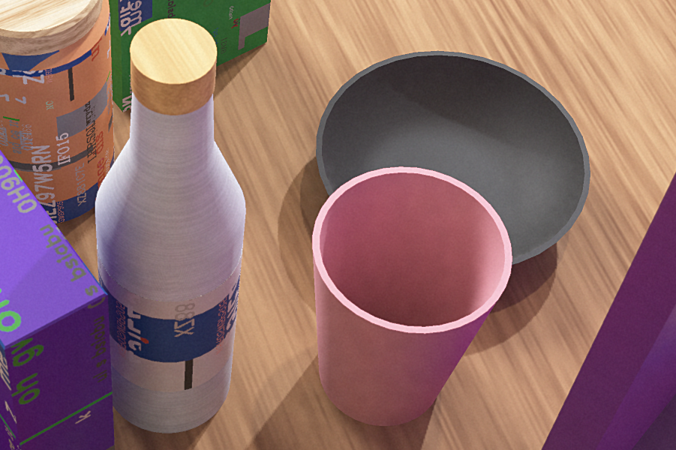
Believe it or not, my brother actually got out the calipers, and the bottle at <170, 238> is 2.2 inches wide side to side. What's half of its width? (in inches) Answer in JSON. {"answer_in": 1.1}
